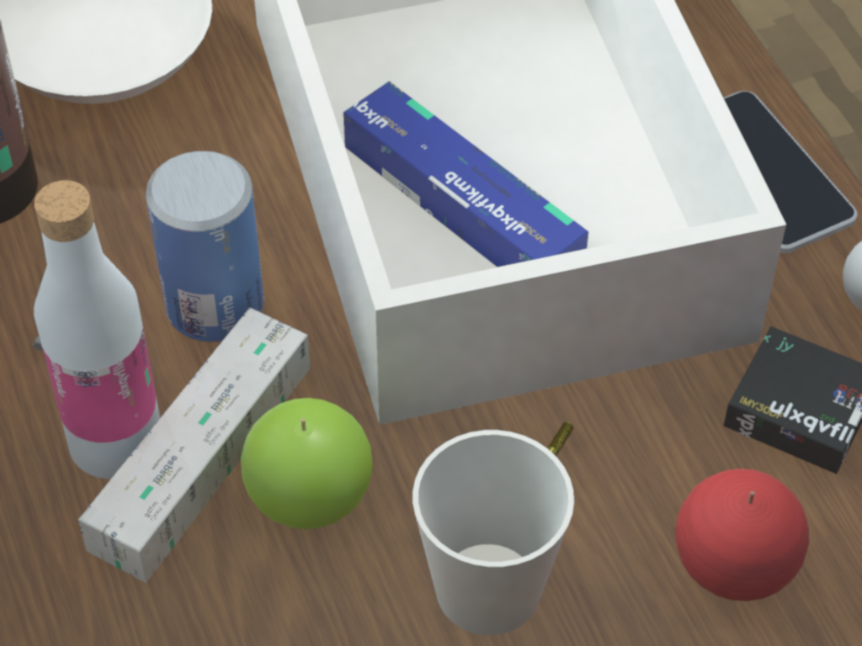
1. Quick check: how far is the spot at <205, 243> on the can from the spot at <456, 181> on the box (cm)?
20.2 centimetres.
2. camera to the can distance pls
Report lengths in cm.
119.6 centimetres.
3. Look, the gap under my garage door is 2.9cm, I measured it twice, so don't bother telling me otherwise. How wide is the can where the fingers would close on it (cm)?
6.4 centimetres.
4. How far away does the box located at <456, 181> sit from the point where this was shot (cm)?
131.4 centimetres.
